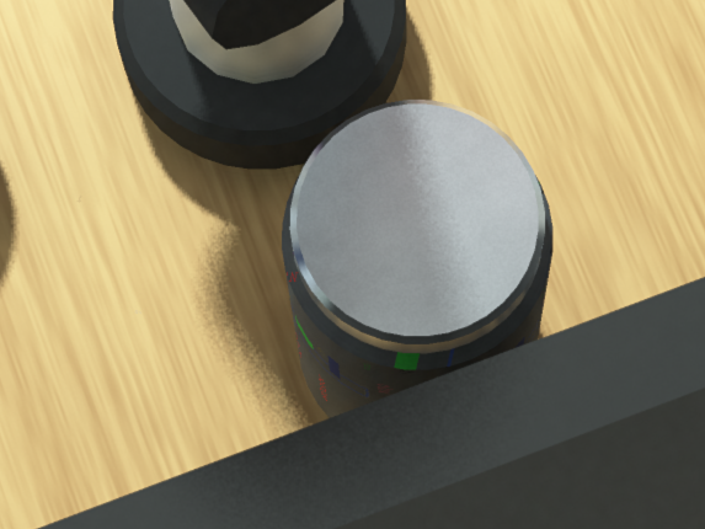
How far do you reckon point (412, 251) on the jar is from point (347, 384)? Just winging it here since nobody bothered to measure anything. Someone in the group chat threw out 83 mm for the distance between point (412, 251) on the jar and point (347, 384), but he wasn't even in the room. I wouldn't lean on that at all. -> A string stretched from point (412, 251) on the jar to point (347, 384) would measure 74 mm.
